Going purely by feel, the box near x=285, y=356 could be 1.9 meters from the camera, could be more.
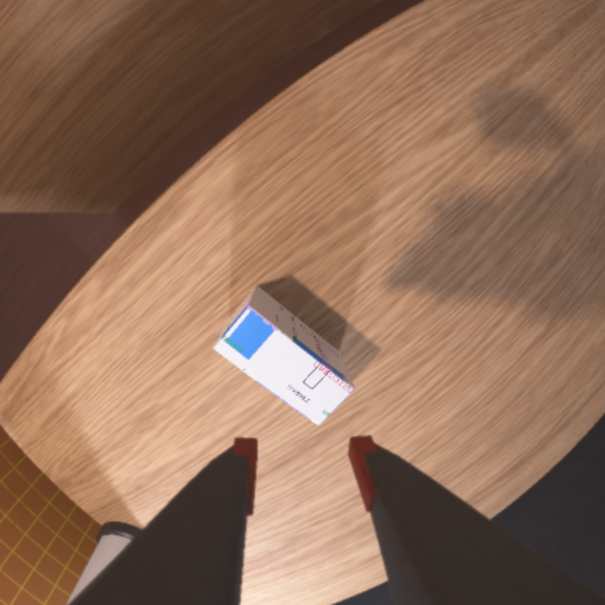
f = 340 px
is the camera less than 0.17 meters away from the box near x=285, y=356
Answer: Nope
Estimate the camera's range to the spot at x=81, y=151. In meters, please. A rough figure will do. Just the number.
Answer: 0.61
